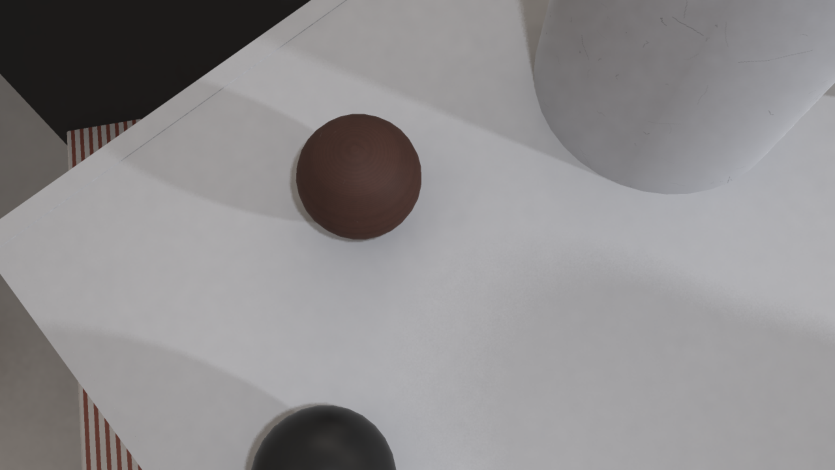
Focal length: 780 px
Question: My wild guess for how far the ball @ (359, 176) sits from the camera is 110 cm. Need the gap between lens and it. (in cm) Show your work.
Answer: Actual size ≈ 3.8 cm
Opposite edges: (296, 176), (421, 176)
Size in the image = 421 - 296 = 125 px
Depth = focal length * actual size / size in the image = 780 * 3.8 / 125 = 23.7 cm
